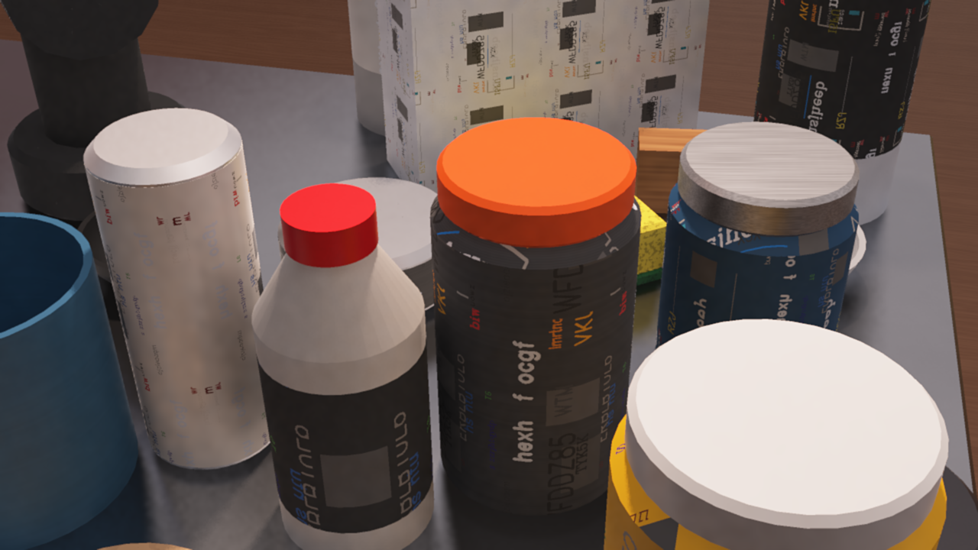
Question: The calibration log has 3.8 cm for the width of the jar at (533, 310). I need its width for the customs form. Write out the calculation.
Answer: True span ≈ 3.8 cm, as given
Answer: 3.8 cm
